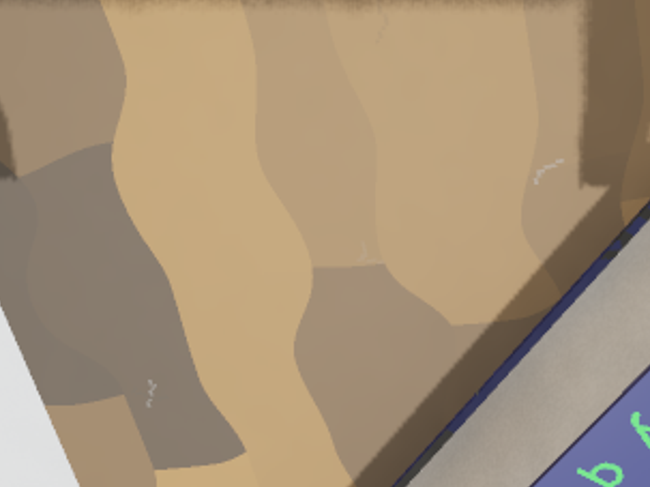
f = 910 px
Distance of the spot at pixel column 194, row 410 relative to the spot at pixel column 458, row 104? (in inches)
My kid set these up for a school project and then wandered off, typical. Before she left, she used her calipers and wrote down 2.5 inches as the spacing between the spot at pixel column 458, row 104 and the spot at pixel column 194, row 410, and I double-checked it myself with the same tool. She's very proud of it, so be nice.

2.5 inches

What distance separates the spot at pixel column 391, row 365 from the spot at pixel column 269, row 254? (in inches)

1 inch

